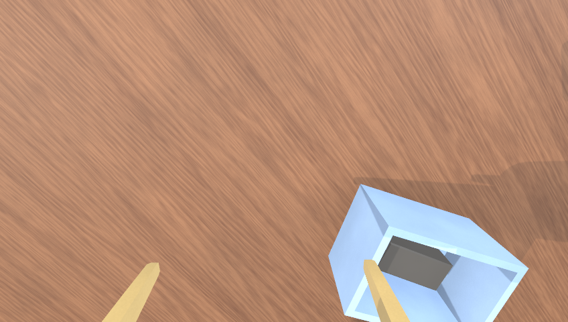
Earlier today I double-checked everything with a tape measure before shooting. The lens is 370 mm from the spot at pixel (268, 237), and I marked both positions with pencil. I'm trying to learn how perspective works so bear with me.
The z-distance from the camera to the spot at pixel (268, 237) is 370 mm.
